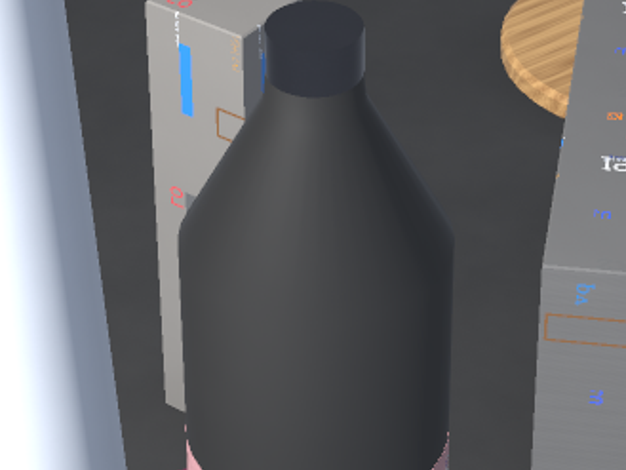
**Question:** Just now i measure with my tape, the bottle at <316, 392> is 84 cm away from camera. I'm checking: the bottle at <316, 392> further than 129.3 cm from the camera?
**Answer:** Nope

